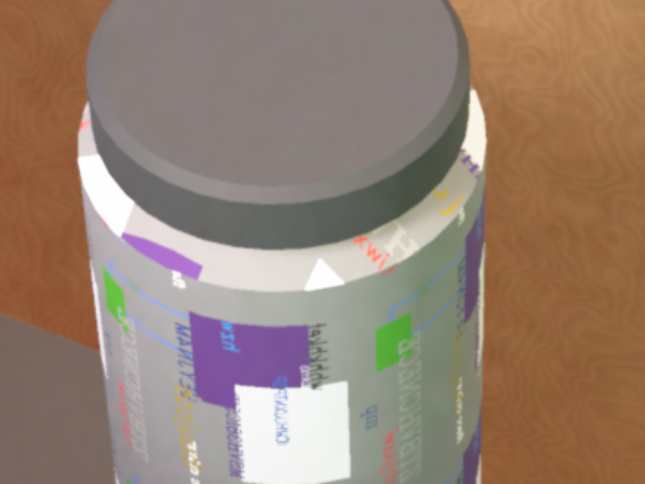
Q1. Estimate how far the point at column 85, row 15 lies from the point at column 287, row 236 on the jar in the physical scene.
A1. 27.3 inches

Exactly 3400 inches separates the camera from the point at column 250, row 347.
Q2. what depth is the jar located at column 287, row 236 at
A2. 21.6 inches

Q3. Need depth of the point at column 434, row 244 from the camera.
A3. 22.2 inches

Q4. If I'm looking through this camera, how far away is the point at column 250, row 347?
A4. About 22.3 inches, going by the photo. Is 3400 inches a typo?

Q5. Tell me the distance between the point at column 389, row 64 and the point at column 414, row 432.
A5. 2.8 inches

